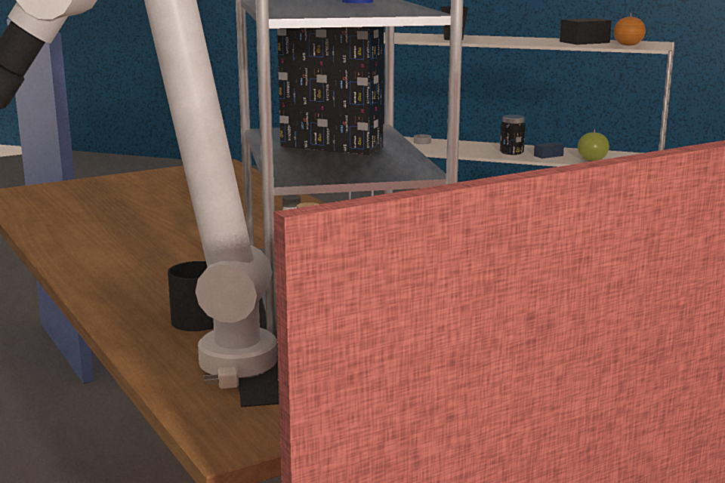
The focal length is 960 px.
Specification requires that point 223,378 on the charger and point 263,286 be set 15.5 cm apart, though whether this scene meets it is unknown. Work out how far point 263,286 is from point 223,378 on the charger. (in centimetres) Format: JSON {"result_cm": 13.3}
